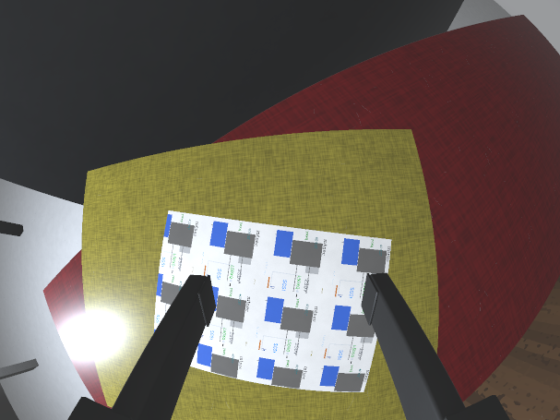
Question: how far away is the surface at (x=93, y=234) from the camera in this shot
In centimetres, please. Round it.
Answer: 31

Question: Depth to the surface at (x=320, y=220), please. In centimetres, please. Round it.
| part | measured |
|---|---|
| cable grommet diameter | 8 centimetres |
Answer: 29

